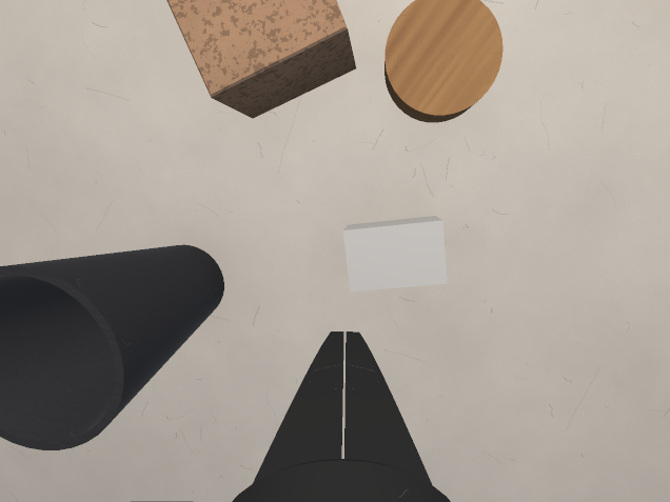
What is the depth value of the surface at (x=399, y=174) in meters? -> 0.193 m
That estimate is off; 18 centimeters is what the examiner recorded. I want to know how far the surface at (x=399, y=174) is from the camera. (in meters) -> 0.18 m
